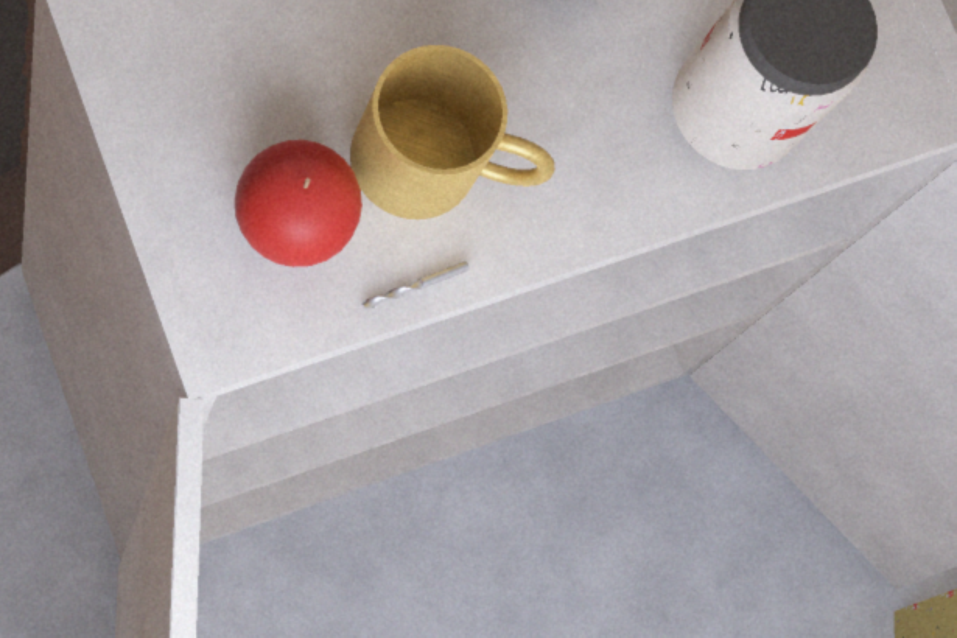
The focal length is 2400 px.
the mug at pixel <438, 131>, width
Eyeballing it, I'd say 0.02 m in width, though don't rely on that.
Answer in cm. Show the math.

Depth ≈ 133.4 cm
Edge pixels: (351, 155), (506, 107)
Size in pixels = sqrt((506 - 351)^2 + (155 - 107)^2) = 162 px
Real size = depth * size in pixels / focal length = 133.4 * 162 / 2400 = 9.0 cm
